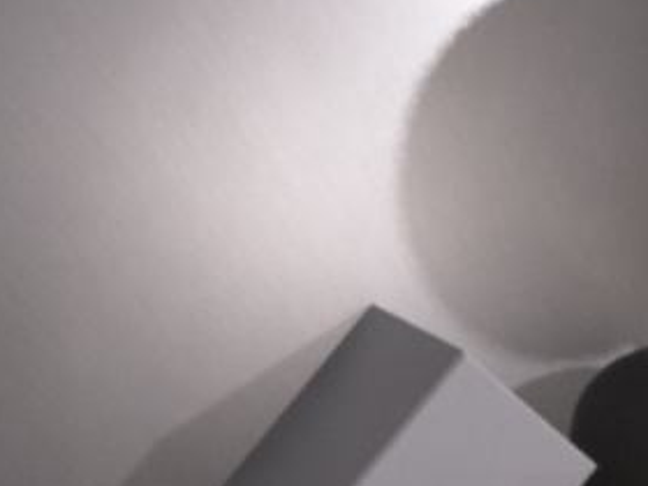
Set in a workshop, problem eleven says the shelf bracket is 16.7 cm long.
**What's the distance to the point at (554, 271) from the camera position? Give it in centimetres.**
19.5 cm.

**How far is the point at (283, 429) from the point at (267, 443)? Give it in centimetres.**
0.7 cm.

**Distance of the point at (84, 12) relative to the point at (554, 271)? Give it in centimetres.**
14.7 cm.

